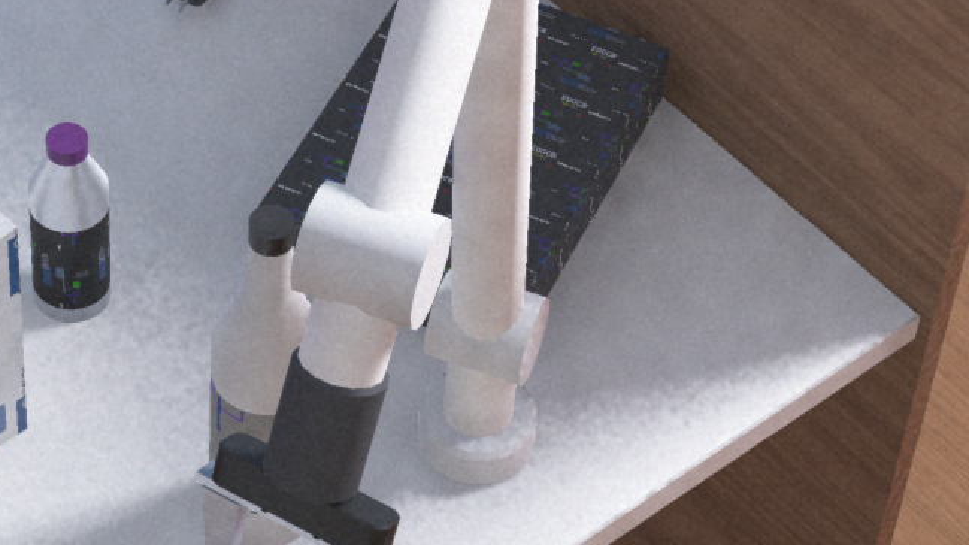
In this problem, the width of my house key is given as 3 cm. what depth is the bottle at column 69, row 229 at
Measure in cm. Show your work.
Real size ≈ 5.5 cm
Edge pixels: (31, 223), (108, 221)
Apparent size = sqrt((108 - 31)^2 + (223 - 221)^2) = 77 px
Focal length ≈ 3430 px
Depth = focal length * real size / apparent size = 3430 * 5.5 / 77 = 245.0 cm
